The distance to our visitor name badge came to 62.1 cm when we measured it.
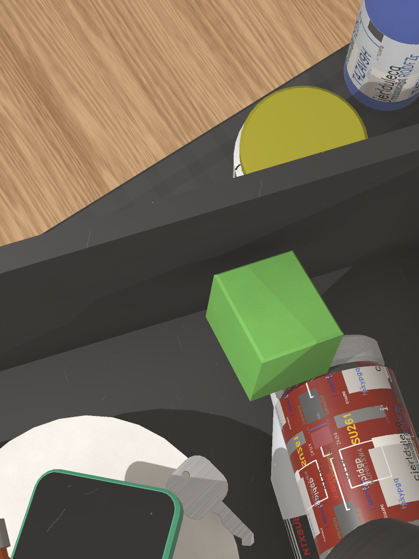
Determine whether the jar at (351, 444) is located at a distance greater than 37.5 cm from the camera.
Yes.
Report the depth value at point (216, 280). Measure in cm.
46.2
